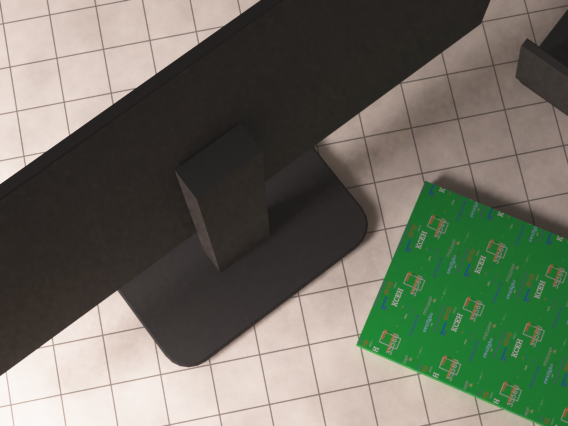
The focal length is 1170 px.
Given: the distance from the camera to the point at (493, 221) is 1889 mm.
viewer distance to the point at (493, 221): 1889 mm
